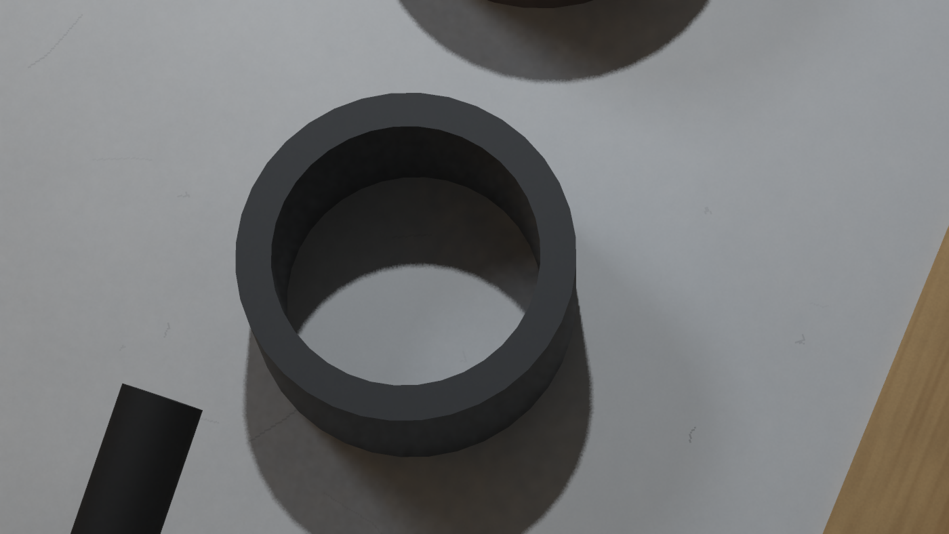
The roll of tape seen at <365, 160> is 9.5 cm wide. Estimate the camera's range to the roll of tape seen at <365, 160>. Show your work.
Real span ≈ 9.5 cm (your figure)
Edges: (236, 274), (575, 274)
Apparent span = 575 - 236 = 339 px
Focal length ≈ 2890 px
Distance = focal length × real span / apparent span = 2890 × 9.5 / 339 = 81.0 cm
